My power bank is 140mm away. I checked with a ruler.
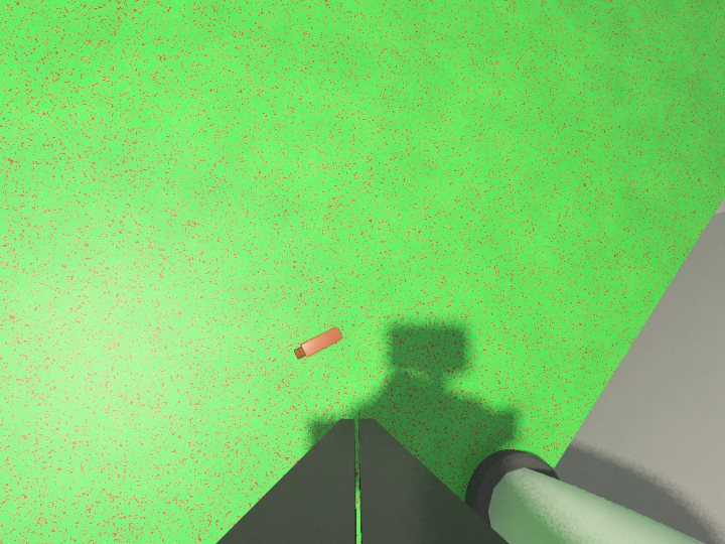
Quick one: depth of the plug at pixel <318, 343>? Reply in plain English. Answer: Somewhere near 365mm.
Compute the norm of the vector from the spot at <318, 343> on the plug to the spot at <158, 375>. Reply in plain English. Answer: Close to 120mm.
